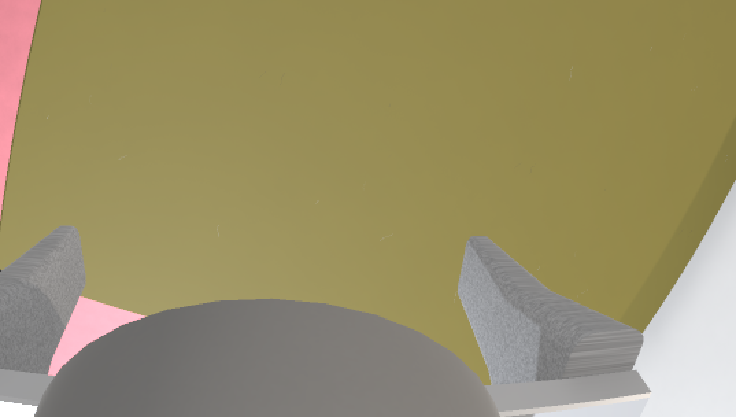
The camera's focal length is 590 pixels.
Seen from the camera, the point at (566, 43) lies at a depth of 44.9 centimetres.
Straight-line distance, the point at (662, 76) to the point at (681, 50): 3.1 centimetres.
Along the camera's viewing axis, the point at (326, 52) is 42 centimetres out.
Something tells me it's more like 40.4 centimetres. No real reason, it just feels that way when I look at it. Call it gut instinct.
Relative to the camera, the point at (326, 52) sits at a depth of 42 centimetres.
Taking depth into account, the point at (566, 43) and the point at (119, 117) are 36 centimetres apart.
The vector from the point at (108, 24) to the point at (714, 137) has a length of 56 centimetres.
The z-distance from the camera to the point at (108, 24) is 38 centimetres.
